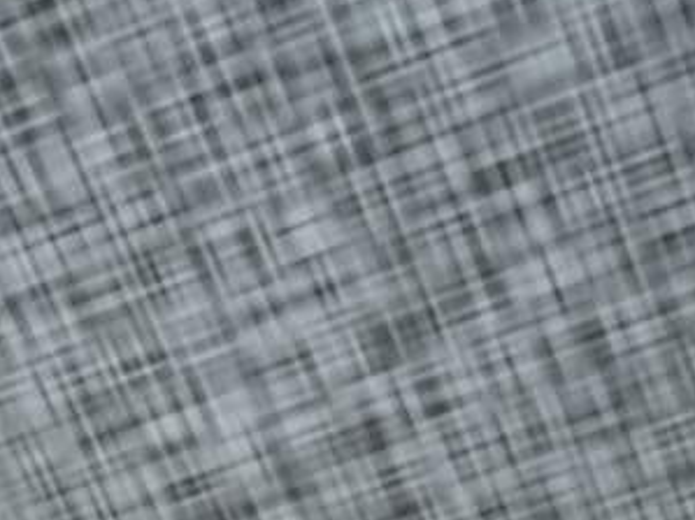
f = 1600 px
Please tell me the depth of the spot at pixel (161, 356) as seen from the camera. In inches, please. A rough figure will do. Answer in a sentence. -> The spot at pixel (161, 356) has a depth from the camera of 16 in.
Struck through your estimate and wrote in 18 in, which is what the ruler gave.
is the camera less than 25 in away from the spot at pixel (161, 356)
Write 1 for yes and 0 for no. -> 1
